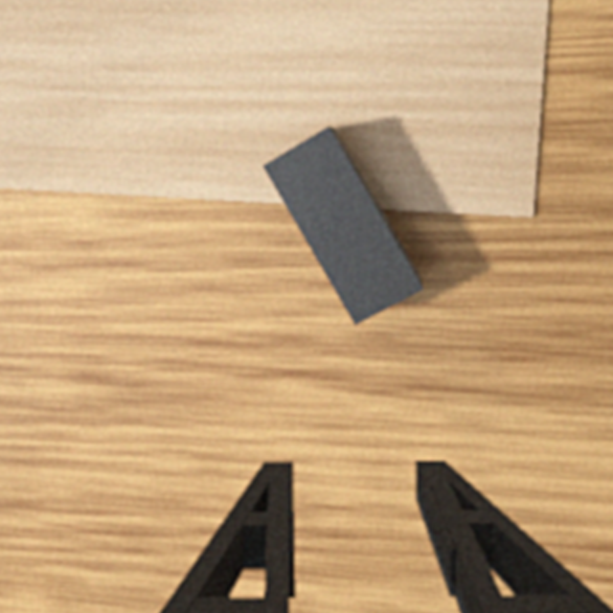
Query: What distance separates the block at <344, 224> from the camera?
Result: 20.2 cm
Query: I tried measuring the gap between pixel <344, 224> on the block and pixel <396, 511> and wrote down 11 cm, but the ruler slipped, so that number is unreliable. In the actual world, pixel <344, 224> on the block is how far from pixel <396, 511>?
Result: 10.6 cm
